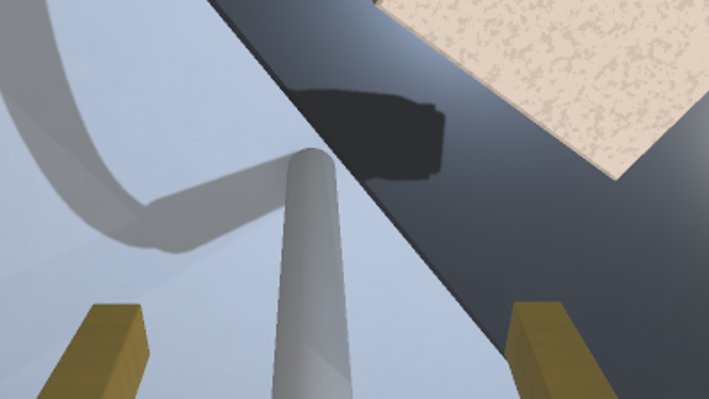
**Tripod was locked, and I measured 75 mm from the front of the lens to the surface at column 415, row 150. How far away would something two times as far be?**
150 mm

